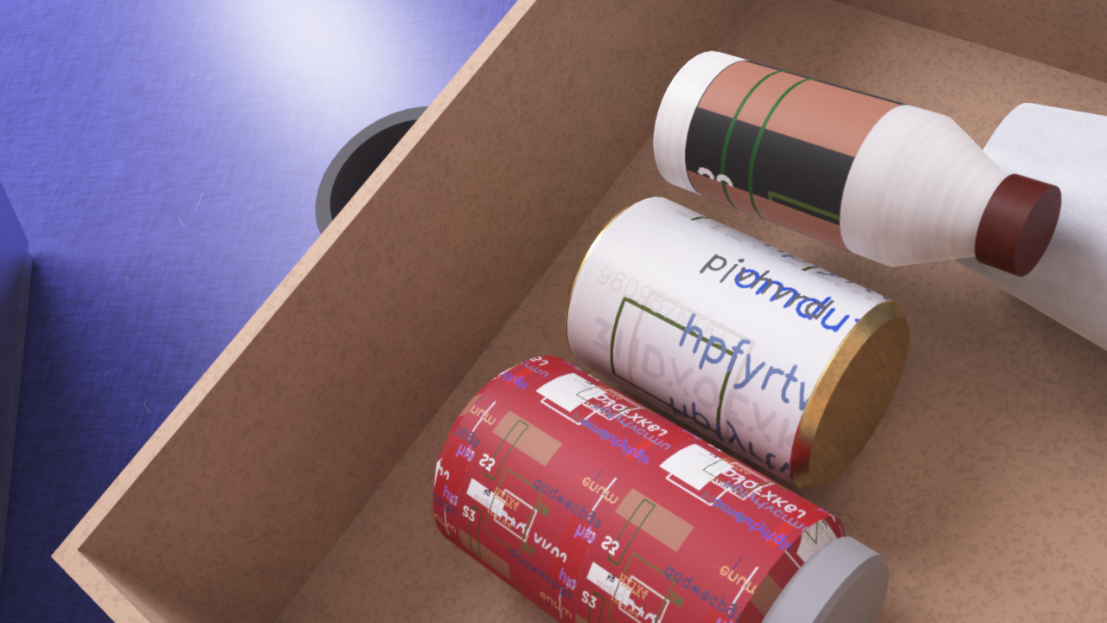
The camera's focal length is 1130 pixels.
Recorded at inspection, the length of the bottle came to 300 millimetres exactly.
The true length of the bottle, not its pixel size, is 300 millimetres.
